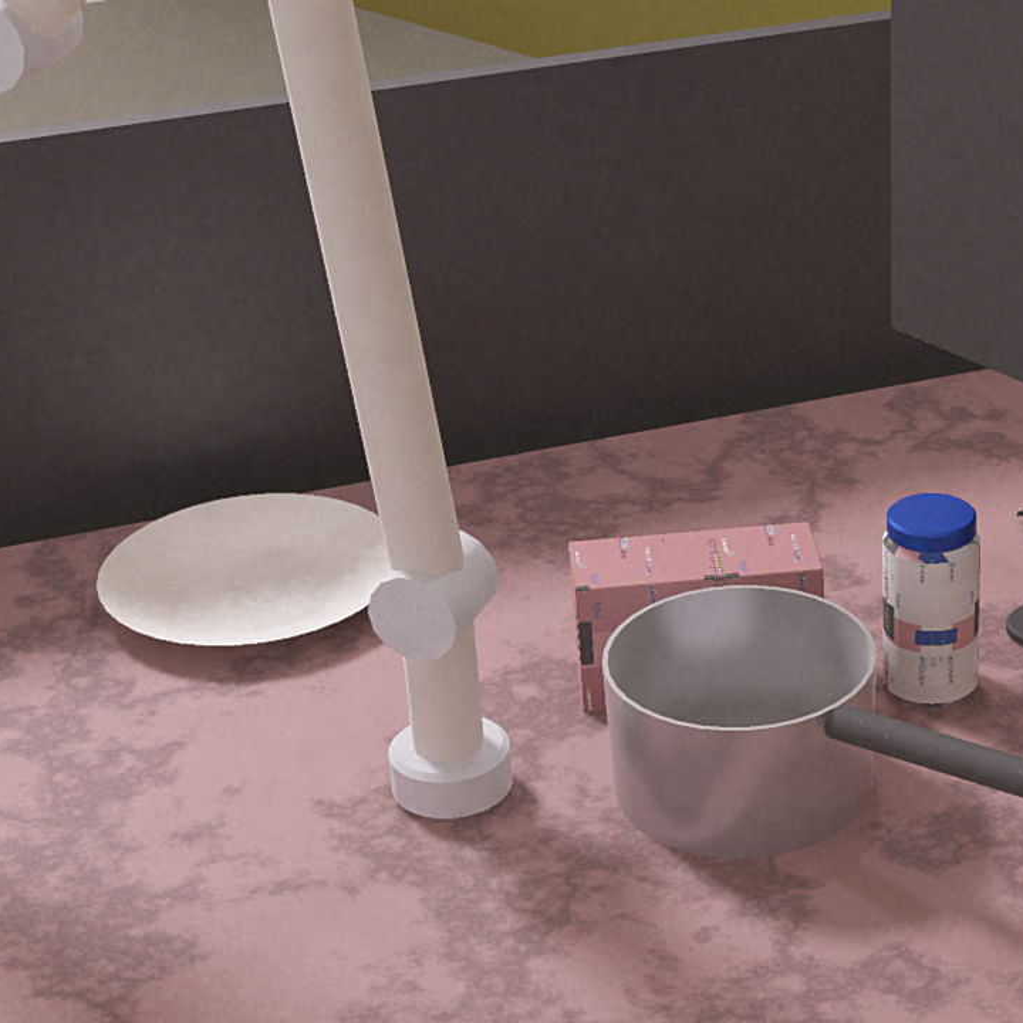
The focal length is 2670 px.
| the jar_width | 0.06 metres |
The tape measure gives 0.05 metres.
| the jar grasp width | 0.05 metres |
